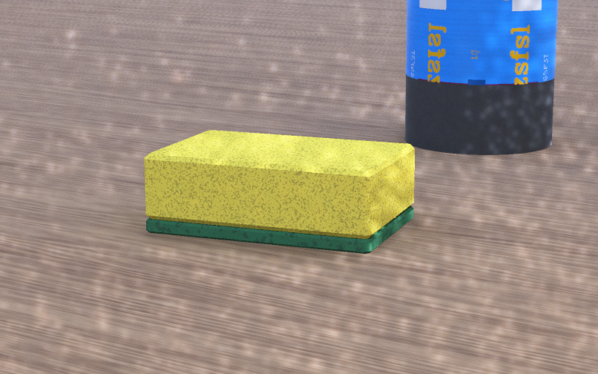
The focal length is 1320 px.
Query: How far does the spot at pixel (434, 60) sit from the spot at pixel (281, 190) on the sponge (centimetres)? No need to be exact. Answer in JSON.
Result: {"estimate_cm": 23}
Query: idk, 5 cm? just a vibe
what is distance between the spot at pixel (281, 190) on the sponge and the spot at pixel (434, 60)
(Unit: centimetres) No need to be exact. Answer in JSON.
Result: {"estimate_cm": 23}
